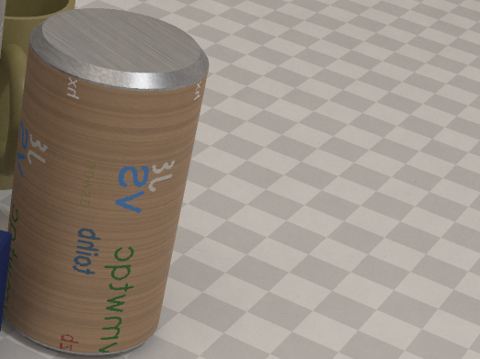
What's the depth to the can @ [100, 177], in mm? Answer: 471 mm.
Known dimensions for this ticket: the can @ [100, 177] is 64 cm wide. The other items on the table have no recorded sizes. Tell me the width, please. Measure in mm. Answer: 64 cm can't be right. It looks like about 64 mm.
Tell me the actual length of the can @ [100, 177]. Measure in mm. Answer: 133 mm.
